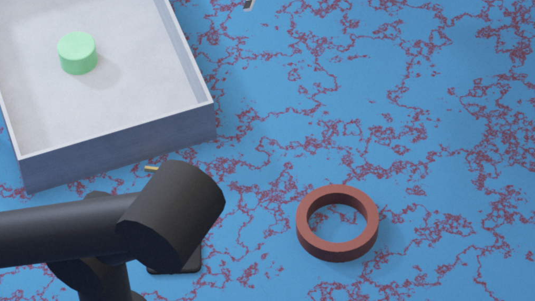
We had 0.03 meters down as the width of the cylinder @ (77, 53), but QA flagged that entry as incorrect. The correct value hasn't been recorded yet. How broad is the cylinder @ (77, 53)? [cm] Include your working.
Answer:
Depth ≈ 209.2 cm
Edge pixels: (59, 57), (95, 49)
Span in pixels = √((95 - 59)² + (57 - 49)²) = 37 px
Focal length ≈ 1530 px
Real span = depth × span in pixels / focal length = 209.2 × 37 / 1530 = 5.1 cm
